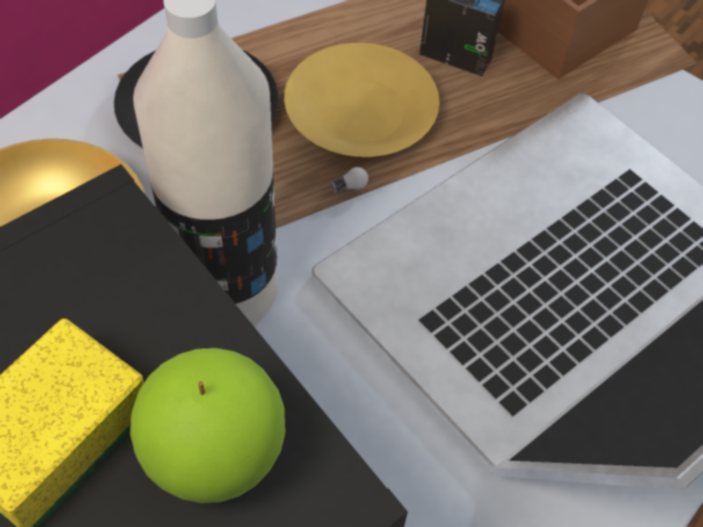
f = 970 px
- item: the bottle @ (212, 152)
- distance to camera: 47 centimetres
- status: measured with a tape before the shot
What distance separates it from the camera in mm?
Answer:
It's 470 millimeters away.
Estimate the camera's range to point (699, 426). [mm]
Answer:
That's 443 millimeters.
